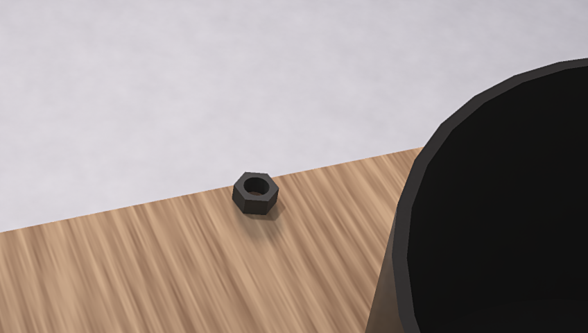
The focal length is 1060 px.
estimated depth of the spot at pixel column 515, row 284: 32 centimeters
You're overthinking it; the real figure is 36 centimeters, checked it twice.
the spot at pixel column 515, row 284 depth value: 36 centimeters
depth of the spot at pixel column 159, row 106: 150 centimeters
